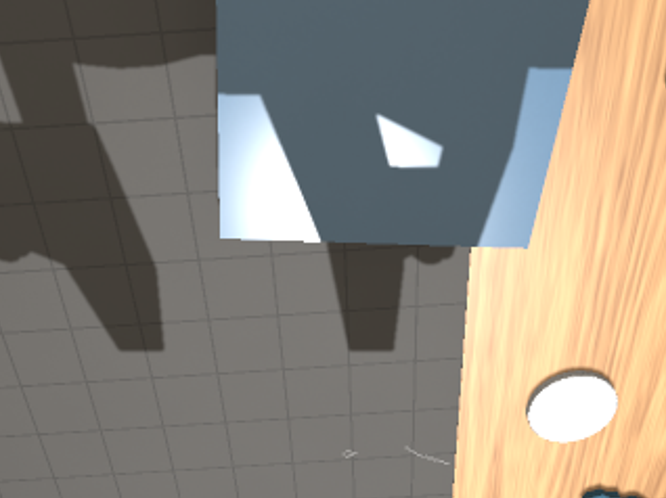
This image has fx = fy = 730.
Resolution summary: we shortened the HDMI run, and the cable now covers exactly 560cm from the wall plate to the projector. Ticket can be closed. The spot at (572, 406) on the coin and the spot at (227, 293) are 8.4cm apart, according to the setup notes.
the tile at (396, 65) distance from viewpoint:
12.3cm
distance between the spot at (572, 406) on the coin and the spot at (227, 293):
8.4cm
